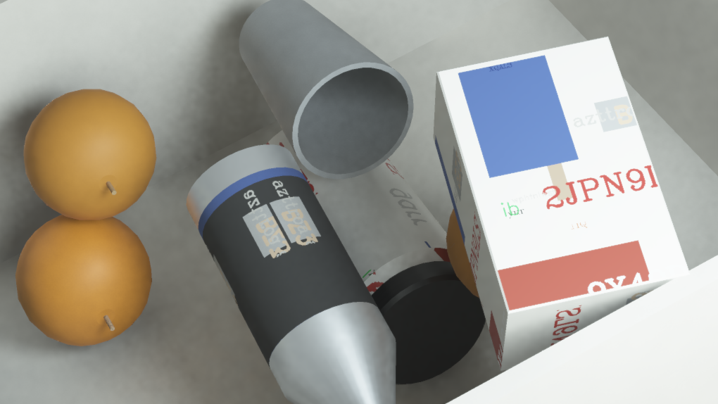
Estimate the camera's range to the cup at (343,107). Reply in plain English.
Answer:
Relative to the camera, the cup at (343,107) sits at a depth of 46.5 inches.
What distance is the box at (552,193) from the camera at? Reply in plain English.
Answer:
Seen from the camera, the box at (552,193) lies at a depth of 37.2 inches.
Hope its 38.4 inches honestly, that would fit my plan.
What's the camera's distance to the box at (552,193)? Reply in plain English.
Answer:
The z-distance from the camera to the box at (552,193) is 37.2 inches.
